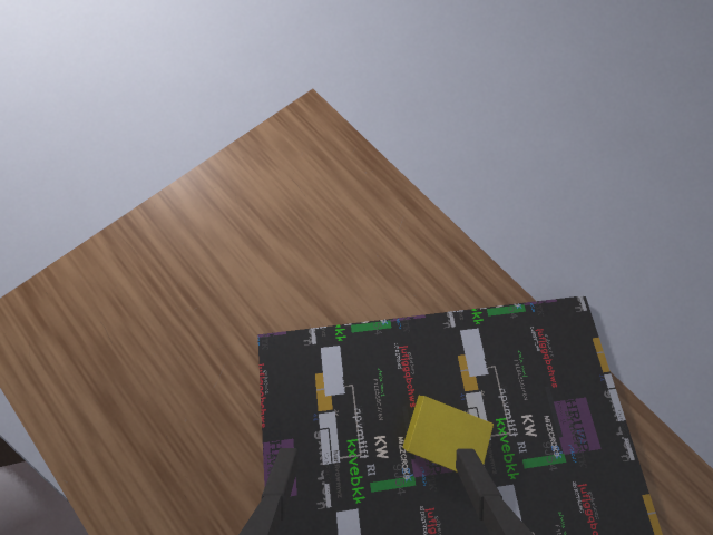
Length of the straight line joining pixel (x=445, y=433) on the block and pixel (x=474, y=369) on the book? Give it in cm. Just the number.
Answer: 5.2
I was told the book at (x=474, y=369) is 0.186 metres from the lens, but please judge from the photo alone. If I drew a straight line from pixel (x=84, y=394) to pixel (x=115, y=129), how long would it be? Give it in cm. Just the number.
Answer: 21.9
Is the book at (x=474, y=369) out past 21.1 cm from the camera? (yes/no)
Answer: yes
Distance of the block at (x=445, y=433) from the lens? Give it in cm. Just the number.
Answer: 23.1
